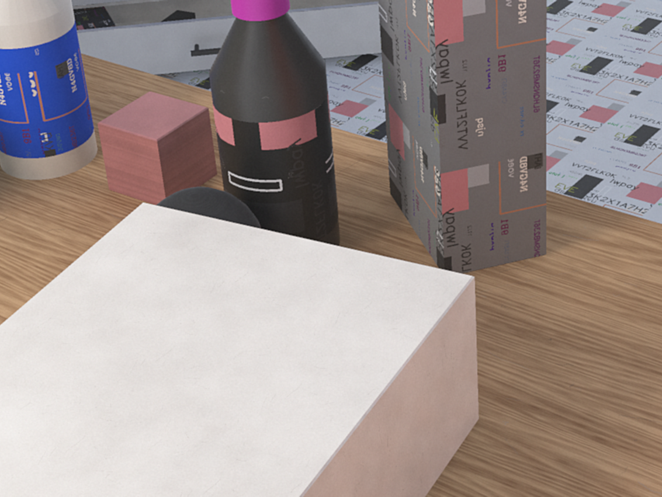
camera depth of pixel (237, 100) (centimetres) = 79
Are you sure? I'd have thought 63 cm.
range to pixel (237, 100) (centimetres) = 79
